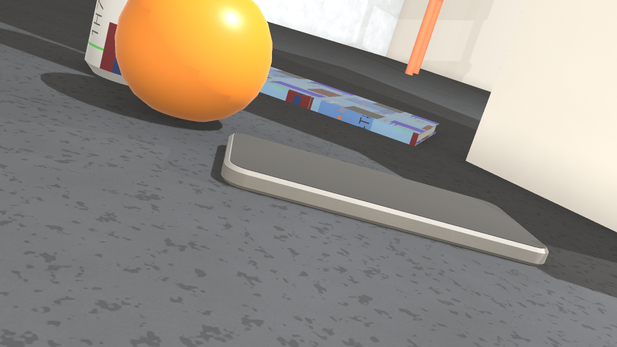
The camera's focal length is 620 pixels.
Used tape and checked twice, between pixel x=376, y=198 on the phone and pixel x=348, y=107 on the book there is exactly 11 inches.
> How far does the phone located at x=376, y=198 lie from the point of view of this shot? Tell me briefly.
The z-distance from the camera to the phone located at x=376, y=198 is 10.2 inches.
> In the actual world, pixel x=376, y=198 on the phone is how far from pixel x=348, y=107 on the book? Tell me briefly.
Straight-line distance, pixel x=376, y=198 on the phone to pixel x=348, y=107 on the book: 11 inches.
